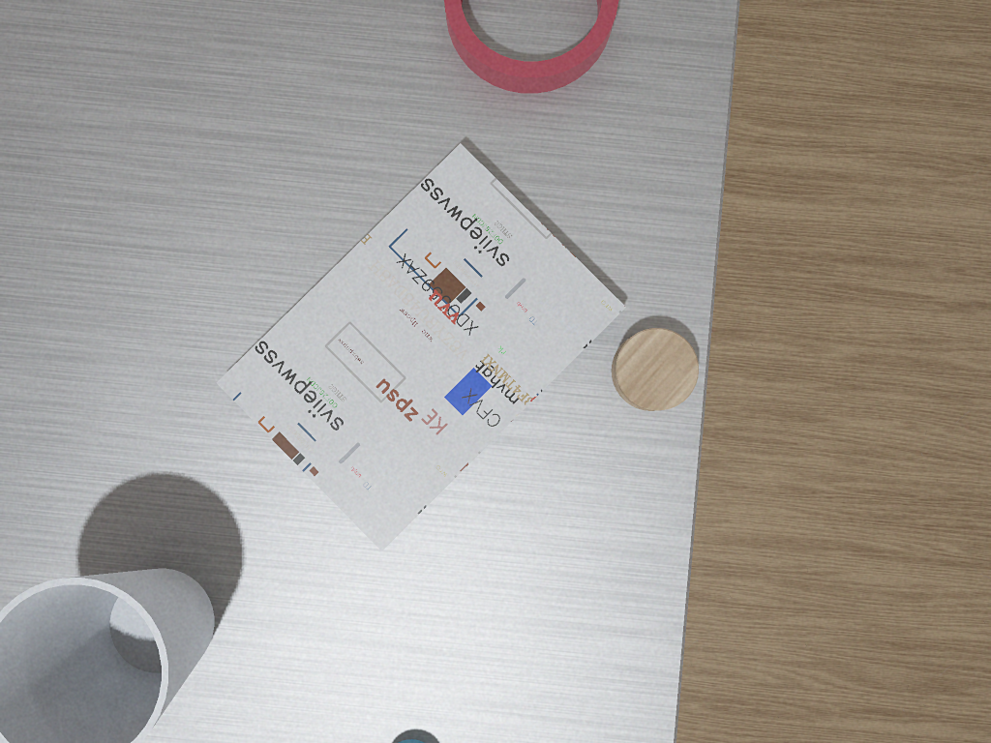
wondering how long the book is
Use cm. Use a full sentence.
Along its longest axis, the book measures 18 cm.
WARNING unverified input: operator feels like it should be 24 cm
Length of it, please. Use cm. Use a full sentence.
The span of the book along its longest direction is 18 cm.
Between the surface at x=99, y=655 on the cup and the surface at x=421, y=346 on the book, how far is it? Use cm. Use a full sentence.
The direct distance between the surface at x=421, y=346 on the book and the surface at x=99, y=655 on the cup works out to 23 cm.
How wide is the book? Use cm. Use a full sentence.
The book has a width of 12.4 cm.
